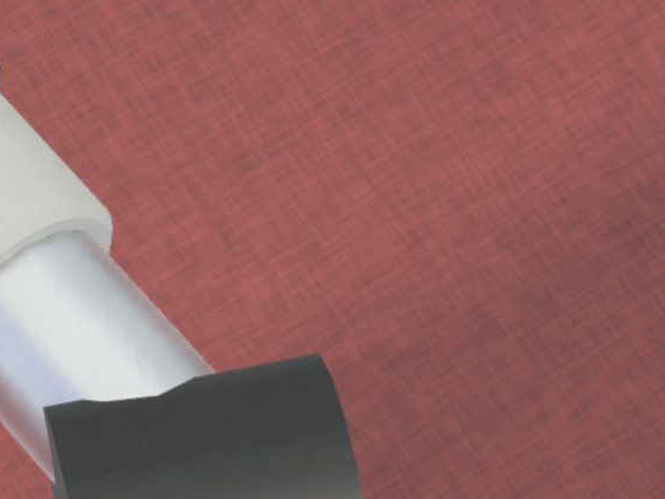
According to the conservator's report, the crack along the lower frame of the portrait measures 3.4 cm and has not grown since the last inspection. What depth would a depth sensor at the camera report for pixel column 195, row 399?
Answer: 73.5 cm
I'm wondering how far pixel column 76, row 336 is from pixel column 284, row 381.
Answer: 5 cm
